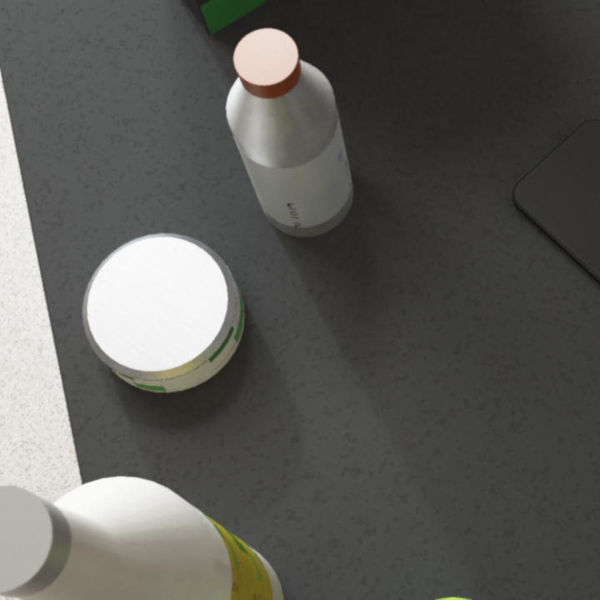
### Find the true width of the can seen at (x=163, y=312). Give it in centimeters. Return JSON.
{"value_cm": 8.8}

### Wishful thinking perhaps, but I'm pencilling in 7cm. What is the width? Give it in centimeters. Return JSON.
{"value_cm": 8.8}

